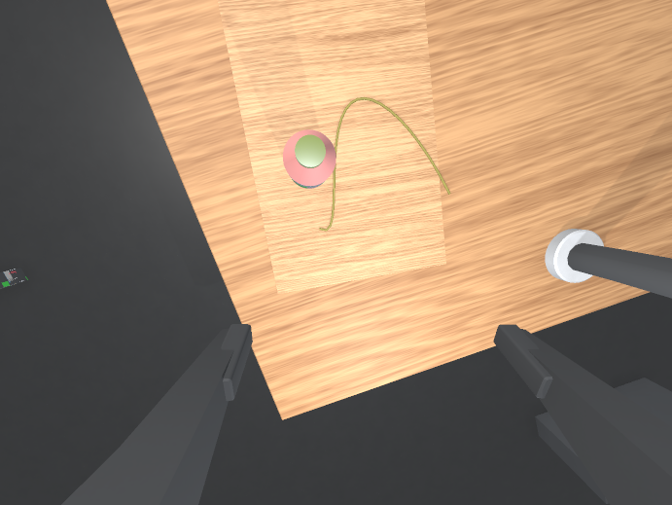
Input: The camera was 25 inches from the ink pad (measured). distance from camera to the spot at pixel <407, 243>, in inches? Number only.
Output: 18.7
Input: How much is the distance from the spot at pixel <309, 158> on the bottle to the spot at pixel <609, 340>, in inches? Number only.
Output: 64.7
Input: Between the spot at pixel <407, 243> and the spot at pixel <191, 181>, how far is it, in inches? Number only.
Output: 13.6
